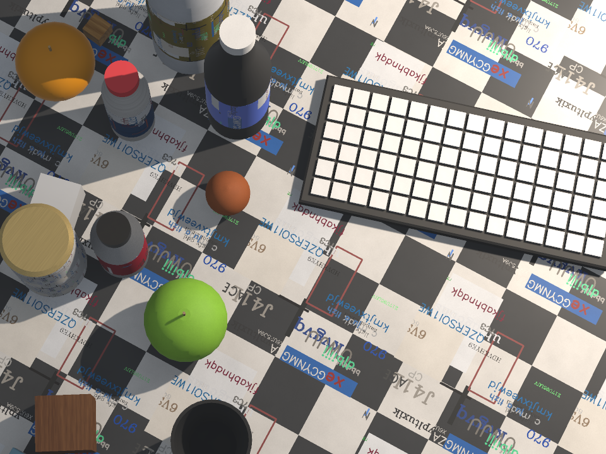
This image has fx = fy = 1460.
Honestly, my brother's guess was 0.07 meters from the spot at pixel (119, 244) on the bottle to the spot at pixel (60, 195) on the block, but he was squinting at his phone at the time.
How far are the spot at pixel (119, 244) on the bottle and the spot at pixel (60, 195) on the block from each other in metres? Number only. 0.12
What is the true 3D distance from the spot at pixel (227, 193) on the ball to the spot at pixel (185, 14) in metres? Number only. 0.19
